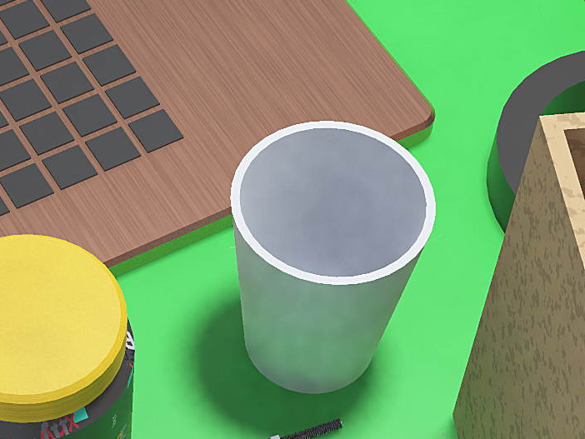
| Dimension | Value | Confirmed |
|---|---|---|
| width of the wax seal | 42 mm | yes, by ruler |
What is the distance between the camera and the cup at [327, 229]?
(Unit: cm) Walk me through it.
Actual size ≈ 6.4 cm
Endpoints: (231, 213), (402, 293)
Size in the image = √((402 - 231)² + (293 - 213)²) = 189 px
Focal length ≈ 2060 px
Depth = focal length · actual size / size in the image = 2060 · 6.4 / 189 = 69.8 cm
